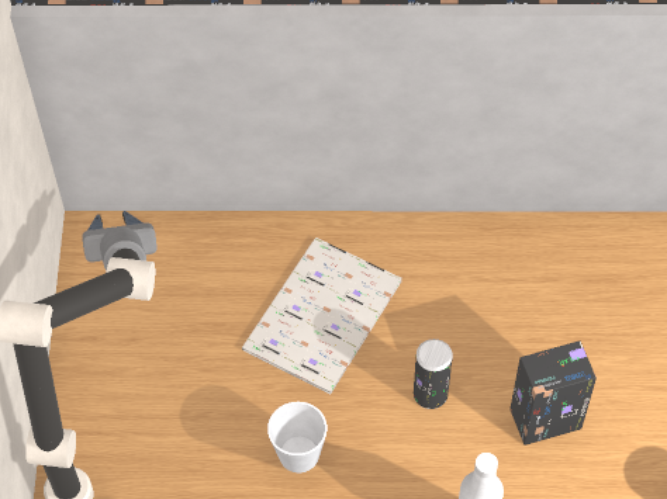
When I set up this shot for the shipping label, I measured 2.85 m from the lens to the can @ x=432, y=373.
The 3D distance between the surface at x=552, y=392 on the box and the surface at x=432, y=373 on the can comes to 0.21 m.
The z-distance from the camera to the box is 2.77 m.
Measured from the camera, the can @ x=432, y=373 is 2.85 m away.
